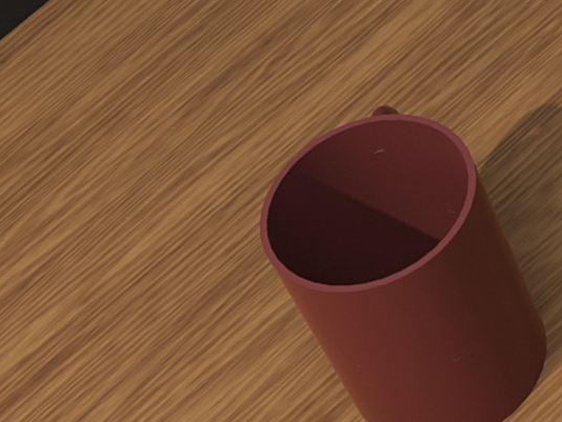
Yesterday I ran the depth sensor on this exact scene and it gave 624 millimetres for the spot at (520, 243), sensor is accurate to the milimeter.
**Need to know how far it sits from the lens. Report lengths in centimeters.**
I'll go with the given 62.4 cm.

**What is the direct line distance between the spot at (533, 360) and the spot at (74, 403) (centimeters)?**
Straight line: 17.4 cm.

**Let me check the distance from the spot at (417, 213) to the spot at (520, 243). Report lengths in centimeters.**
Straight line: 4.8 cm.

